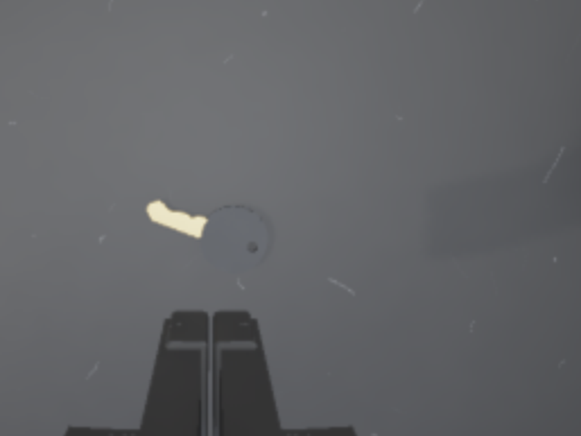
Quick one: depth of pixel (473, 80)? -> 259 millimeters.
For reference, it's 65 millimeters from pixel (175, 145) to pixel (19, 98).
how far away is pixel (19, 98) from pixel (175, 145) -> 65 millimeters.
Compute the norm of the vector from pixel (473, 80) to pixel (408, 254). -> 75 millimeters.
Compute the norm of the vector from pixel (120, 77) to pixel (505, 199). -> 164 millimeters.
